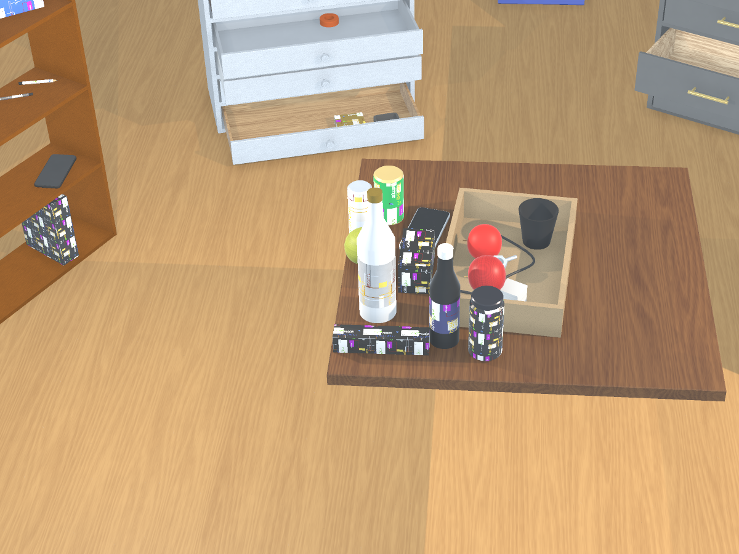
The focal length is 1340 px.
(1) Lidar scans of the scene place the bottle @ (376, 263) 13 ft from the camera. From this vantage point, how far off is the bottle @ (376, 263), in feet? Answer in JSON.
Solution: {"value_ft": 13}
